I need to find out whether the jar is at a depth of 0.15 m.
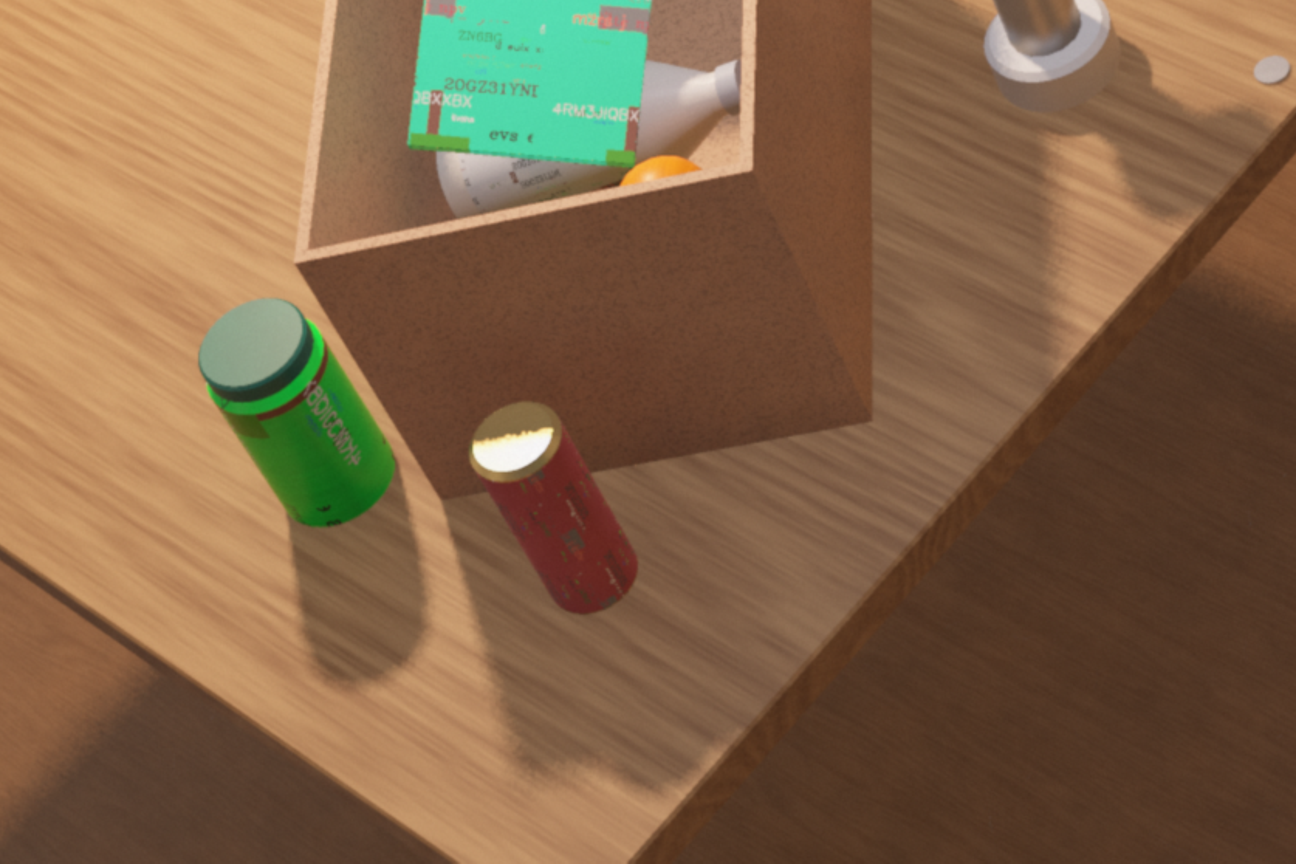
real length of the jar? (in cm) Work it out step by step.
Distance from the camera ≈ 232.7 cm
Edges: (229, 311), (363, 512)
Size in pixels = sqrt((363 - 229)^2 + (512 - 311)^2) = 242 px
Focal length ≈ 4060 px
Physical size = distance from the camera * size in pixels / focal length = 232.7 * 242 / 4060 = 13.9 cm
